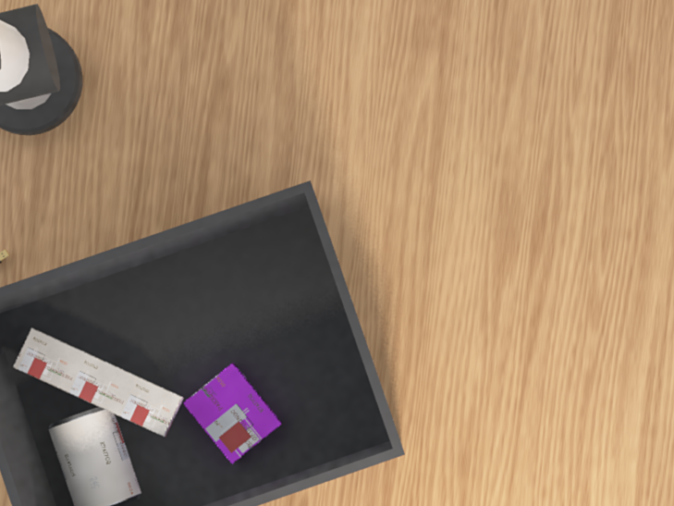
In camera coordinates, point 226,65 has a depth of 2.56 metres.
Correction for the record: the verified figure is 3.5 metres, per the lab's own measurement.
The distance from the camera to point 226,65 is 3.5 metres.
